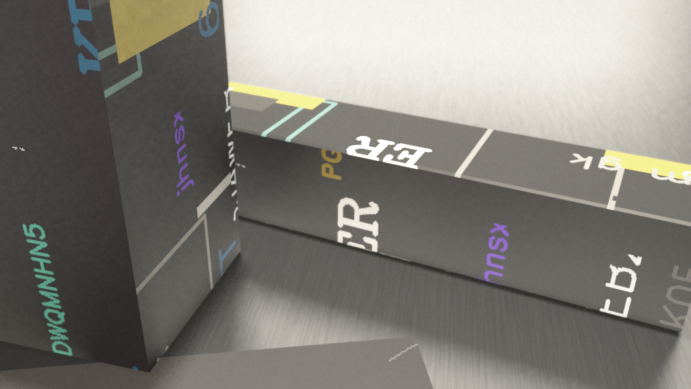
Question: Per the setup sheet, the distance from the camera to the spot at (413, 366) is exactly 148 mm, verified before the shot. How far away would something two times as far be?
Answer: 296 mm

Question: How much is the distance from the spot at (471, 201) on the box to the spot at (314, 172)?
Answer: 42 mm

